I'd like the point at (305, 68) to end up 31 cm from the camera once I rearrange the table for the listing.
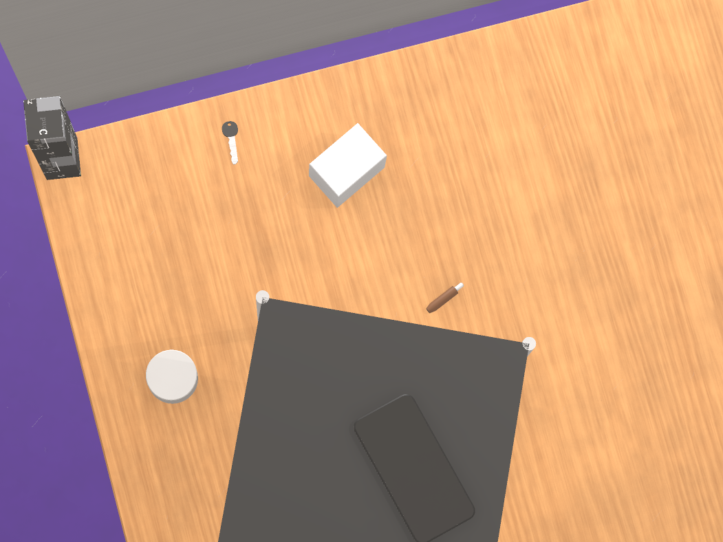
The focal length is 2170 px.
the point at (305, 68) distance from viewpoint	319 cm
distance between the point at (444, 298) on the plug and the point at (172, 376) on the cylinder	33 cm
